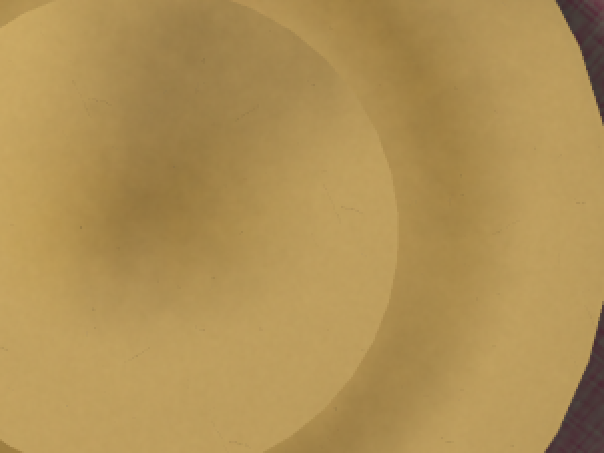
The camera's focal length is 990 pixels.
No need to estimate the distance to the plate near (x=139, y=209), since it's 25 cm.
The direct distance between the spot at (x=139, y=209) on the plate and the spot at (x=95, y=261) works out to 1.8 cm.
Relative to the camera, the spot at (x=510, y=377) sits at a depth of 26.5 cm.
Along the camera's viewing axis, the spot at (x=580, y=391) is 28.5 cm out.
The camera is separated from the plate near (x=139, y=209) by 25 cm.
